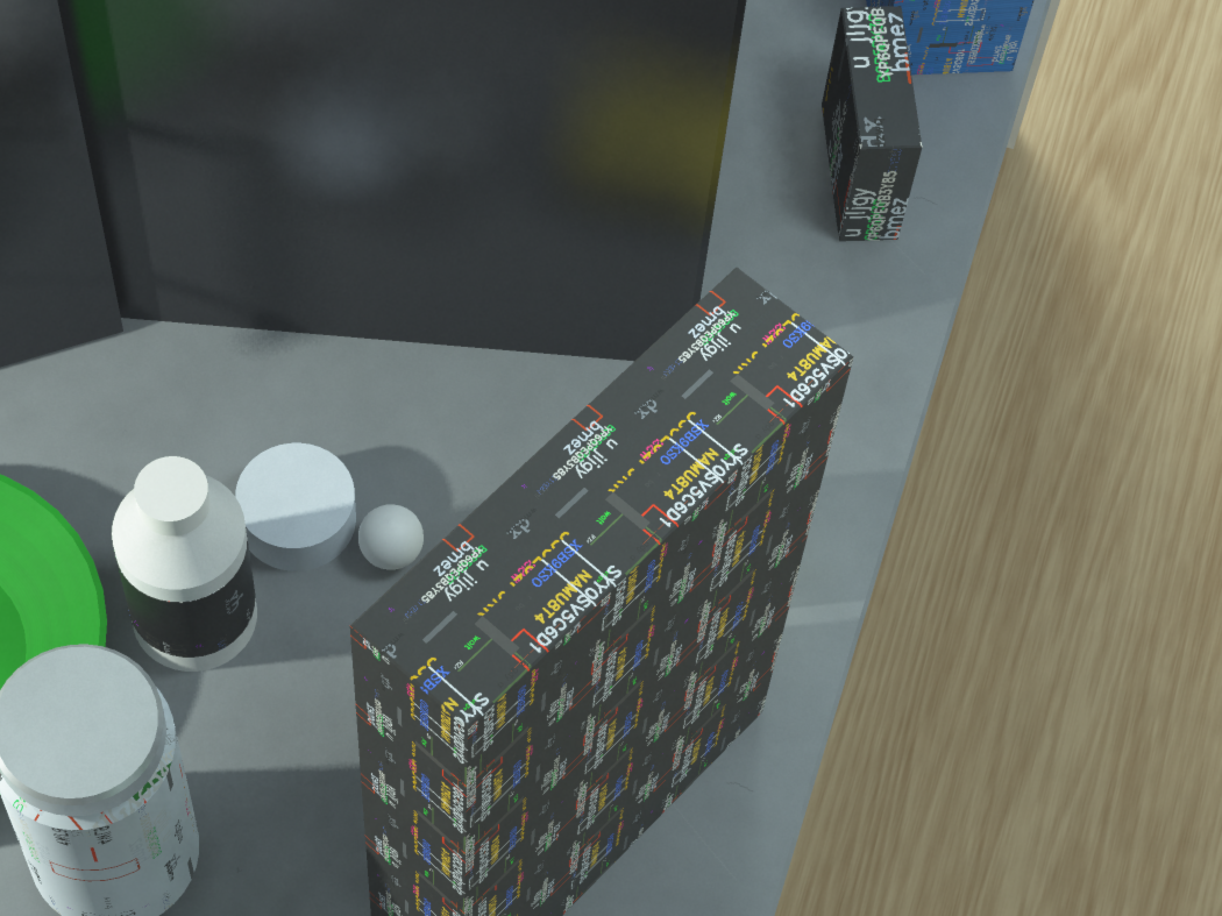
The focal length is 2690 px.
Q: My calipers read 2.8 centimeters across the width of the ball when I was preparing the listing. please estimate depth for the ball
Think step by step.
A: Real size ≈ 2.8 cm (from the question)
Edges: (359, 537), (423, 537)
Size in the image = 423 - 359 = 64 px
Distance from the camera = focal length * real size / size in the image = 2690 * 2.8 / 64 = 117.7 cm
